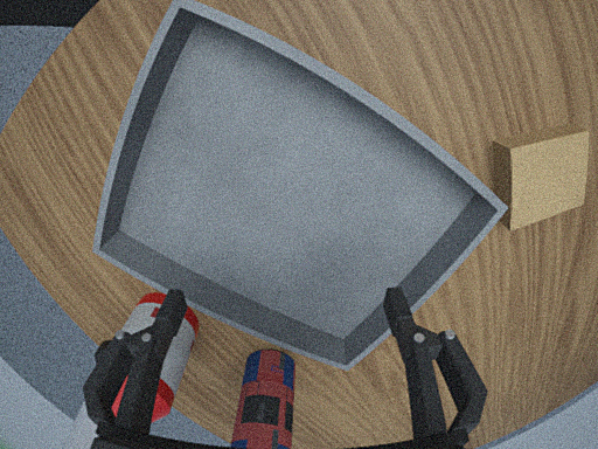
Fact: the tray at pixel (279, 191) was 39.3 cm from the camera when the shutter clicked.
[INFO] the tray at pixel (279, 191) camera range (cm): 39.3
